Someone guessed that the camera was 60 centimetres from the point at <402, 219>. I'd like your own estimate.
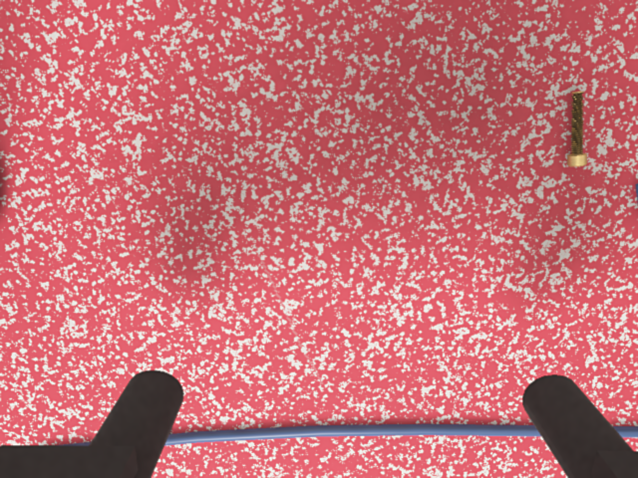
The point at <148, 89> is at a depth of 12.5 centimetres.
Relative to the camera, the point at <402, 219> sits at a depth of 13.4 centimetres.
